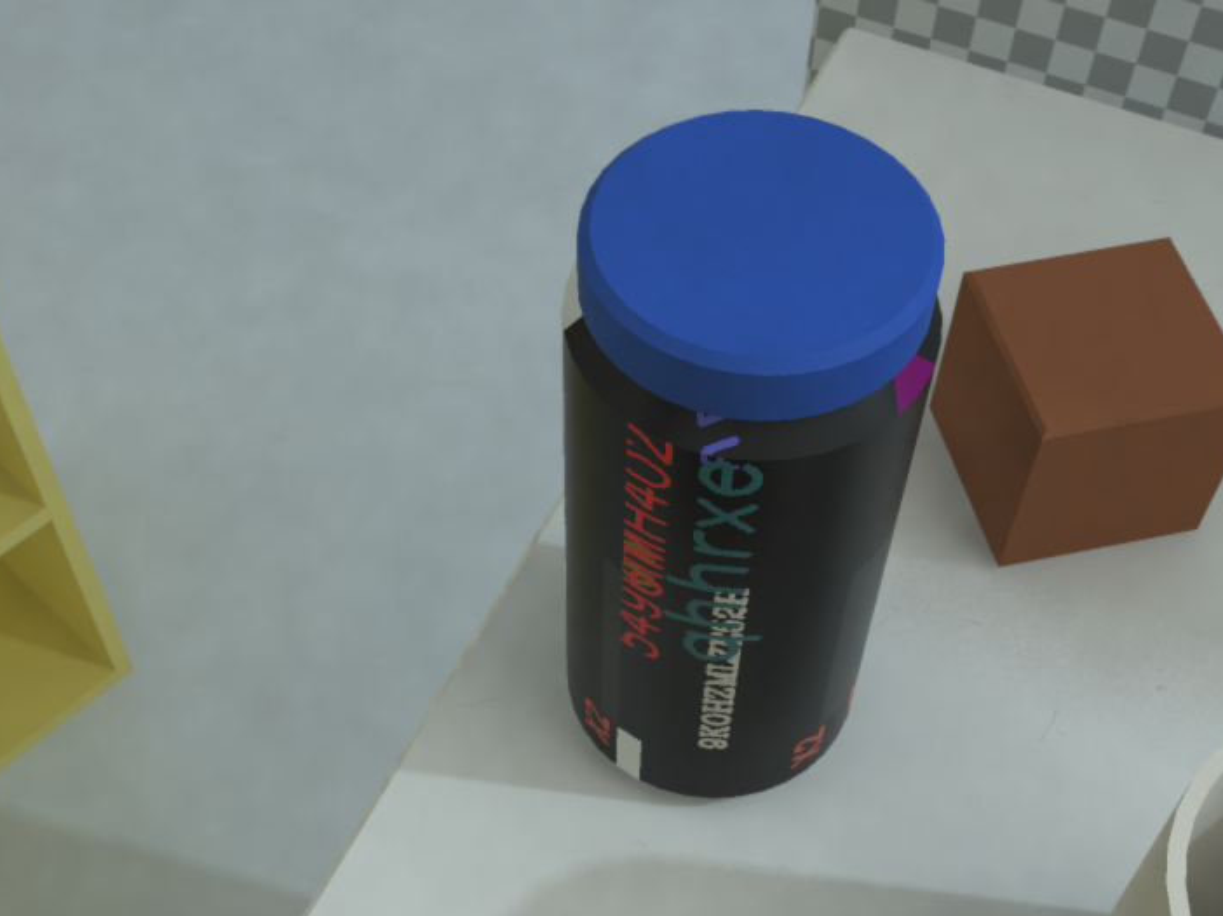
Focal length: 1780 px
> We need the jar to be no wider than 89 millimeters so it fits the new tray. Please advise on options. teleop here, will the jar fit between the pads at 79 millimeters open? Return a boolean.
True
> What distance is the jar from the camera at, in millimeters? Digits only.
290
